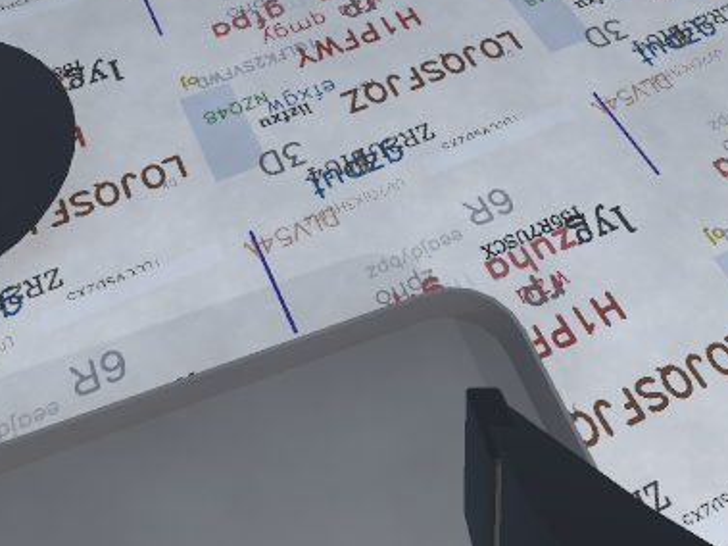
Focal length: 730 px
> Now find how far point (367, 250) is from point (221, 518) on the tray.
16.1 centimetres
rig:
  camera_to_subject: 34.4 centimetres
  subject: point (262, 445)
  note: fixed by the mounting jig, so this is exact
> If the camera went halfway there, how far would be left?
17.2 centimetres
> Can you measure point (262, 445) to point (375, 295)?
9.3 centimetres
